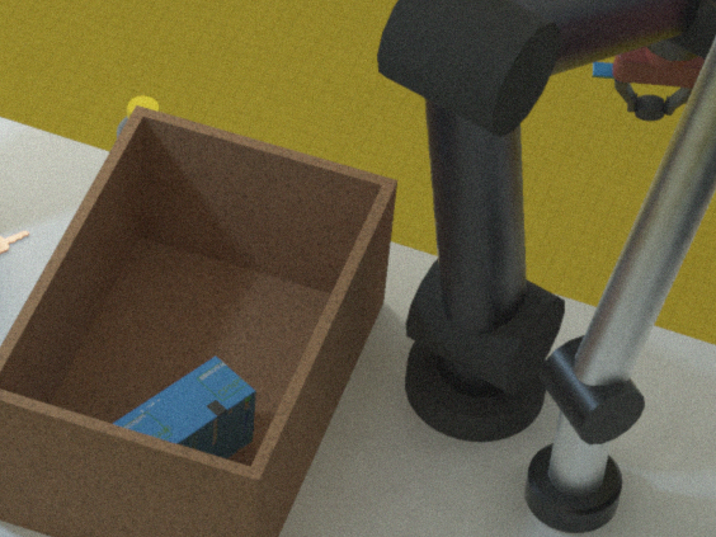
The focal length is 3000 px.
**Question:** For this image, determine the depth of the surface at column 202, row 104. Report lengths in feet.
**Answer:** 14.2 feet

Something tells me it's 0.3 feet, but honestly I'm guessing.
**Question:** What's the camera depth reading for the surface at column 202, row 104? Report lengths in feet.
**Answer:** 14.2 feet

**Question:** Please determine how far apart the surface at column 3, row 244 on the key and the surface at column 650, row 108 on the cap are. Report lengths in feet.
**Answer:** 2.1 feet

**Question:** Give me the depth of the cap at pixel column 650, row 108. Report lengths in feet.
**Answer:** 9.4 feet

